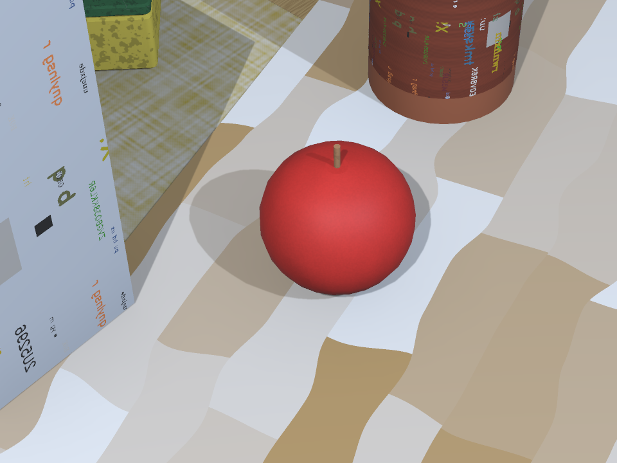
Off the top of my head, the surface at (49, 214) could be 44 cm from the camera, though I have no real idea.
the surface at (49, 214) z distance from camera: 46.7 cm.
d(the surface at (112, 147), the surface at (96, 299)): 10.7 cm.
